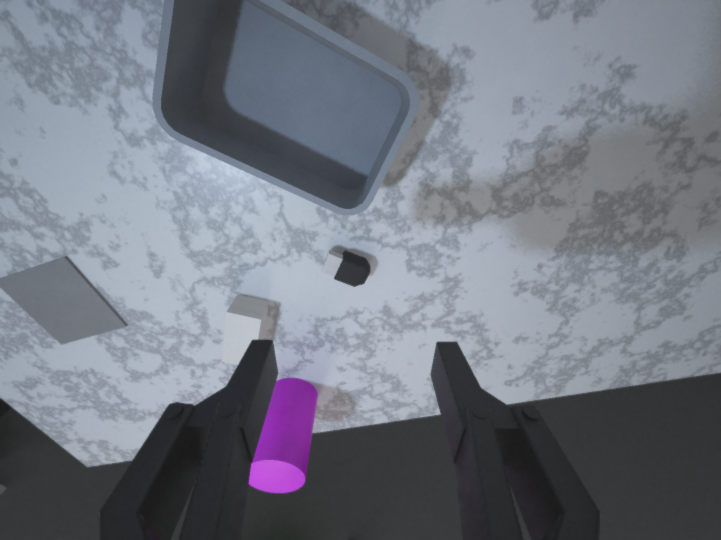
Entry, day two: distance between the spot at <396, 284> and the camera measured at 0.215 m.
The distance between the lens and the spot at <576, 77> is 0.153 m.
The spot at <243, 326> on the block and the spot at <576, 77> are 0.238 m apart.
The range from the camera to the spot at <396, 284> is 0.215 m.
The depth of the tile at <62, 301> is 0.223 m.
